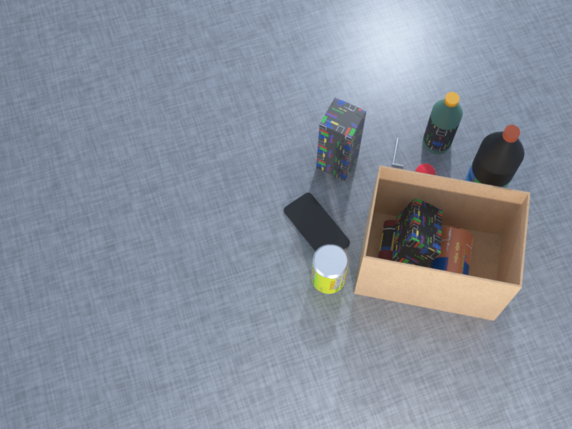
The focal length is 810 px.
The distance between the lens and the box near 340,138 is 1.7 m.
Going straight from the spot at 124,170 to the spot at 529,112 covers 1 m.
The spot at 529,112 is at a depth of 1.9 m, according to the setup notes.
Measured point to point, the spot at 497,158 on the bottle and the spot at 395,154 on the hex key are 0.3 m apart.
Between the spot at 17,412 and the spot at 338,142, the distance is 0.8 m.
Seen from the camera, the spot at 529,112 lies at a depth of 1.9 m.
